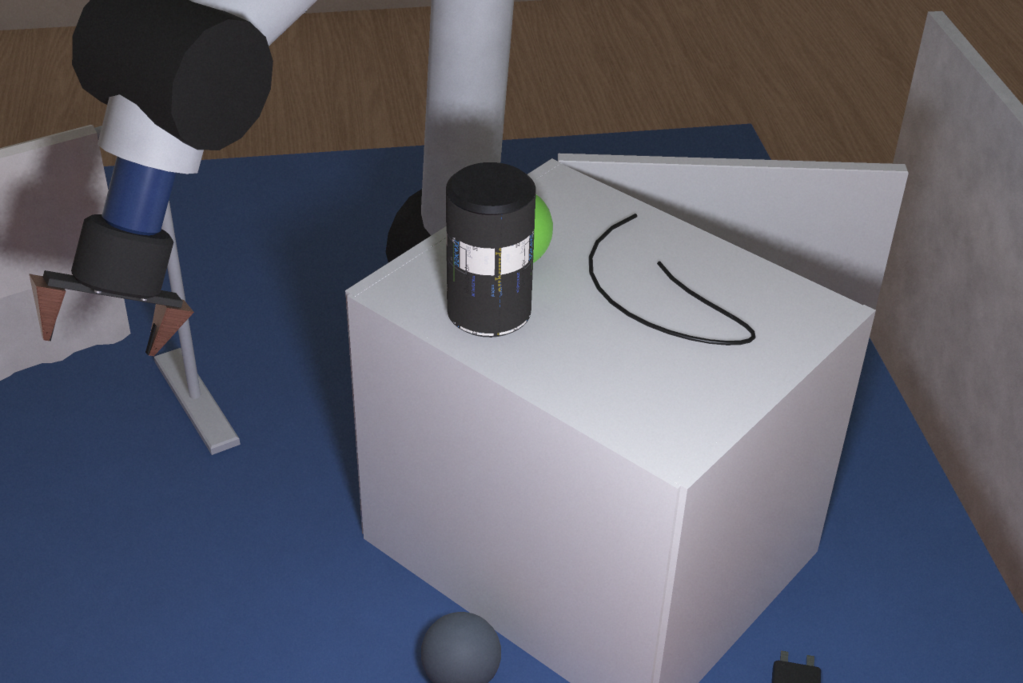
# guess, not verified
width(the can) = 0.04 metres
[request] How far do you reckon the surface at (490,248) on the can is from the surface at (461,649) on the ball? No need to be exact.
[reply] My estimate is 0.34 metres.
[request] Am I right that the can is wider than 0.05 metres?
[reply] Yes
